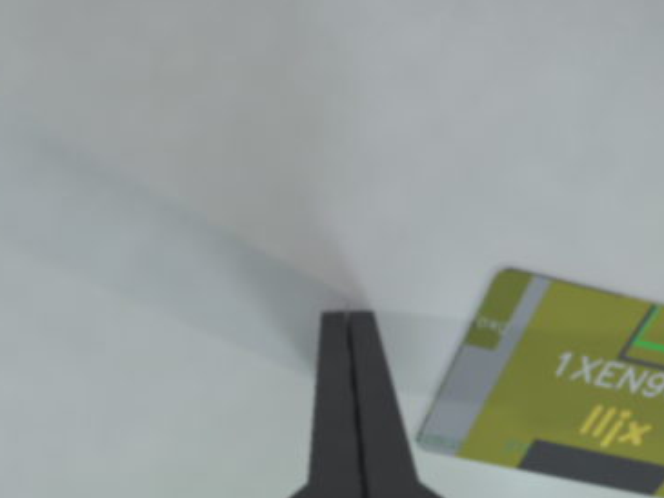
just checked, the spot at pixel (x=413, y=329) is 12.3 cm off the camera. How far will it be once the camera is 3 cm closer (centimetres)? 9.3 cm
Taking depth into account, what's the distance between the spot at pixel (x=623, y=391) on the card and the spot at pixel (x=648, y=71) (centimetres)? 8.9 cm
